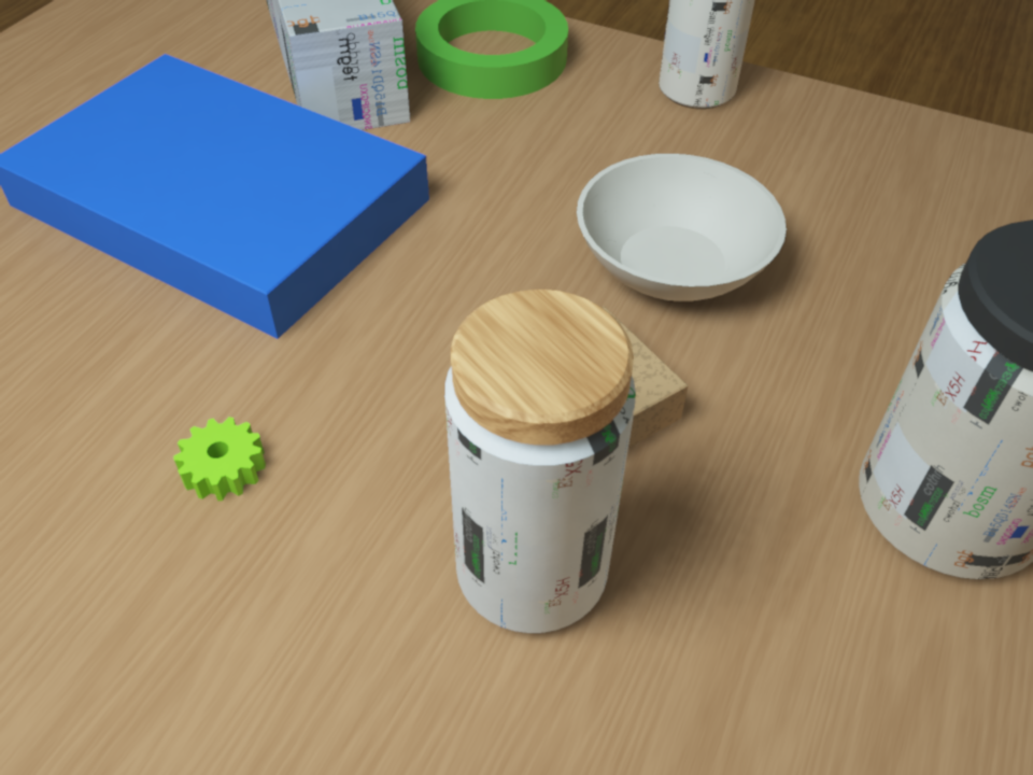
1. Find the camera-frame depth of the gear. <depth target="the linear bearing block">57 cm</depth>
Around 45 cm.
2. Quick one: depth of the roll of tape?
The camera is 65 cm from the roll of tape.
